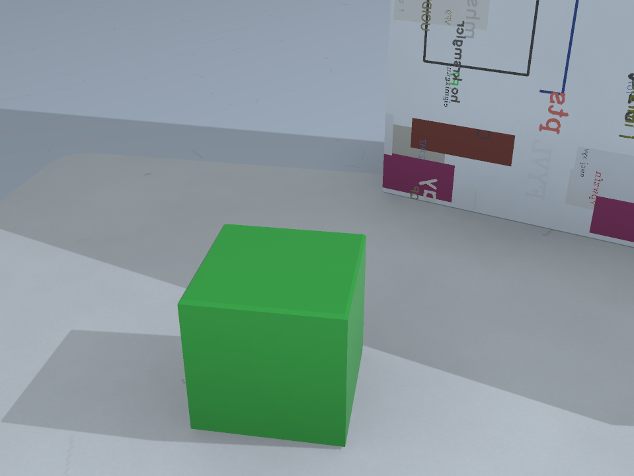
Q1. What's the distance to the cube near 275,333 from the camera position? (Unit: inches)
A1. 6.1 in

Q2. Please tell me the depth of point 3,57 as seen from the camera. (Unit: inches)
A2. 17.8 in

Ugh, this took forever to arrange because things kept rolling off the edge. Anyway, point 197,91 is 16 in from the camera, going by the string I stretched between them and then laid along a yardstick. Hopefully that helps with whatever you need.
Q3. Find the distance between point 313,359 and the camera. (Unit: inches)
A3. 6.3 in

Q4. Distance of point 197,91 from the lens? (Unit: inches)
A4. 16 in

